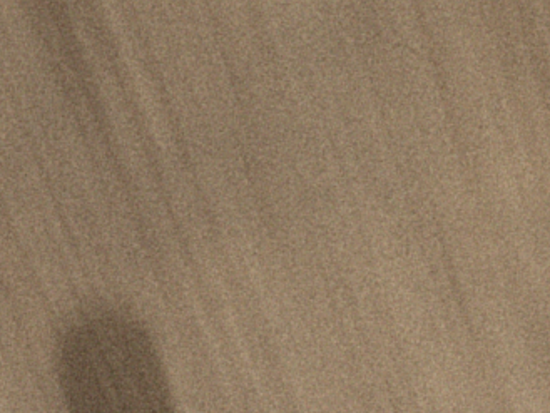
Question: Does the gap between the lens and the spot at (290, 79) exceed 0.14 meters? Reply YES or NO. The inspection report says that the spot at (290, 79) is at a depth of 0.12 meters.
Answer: NO

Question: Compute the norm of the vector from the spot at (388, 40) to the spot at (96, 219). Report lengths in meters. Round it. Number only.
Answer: 0.04

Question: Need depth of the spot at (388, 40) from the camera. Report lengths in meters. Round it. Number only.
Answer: 0.12

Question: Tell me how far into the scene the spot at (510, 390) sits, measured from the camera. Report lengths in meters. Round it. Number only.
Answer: 0.13

